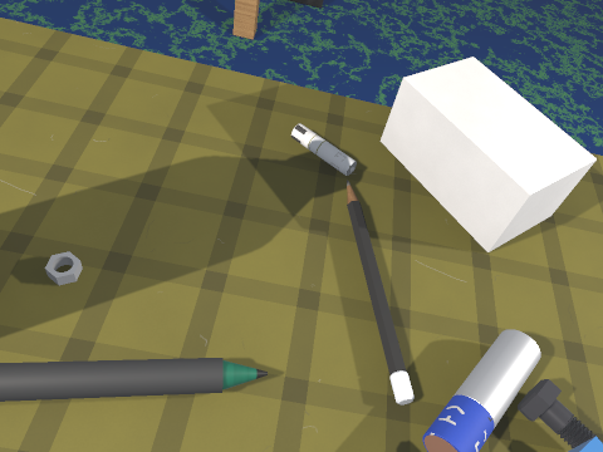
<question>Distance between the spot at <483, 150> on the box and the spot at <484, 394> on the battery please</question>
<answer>126 mm</answer>
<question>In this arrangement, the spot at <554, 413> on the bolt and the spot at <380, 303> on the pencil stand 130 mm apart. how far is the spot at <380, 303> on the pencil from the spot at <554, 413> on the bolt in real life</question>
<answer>130 mm</answer>
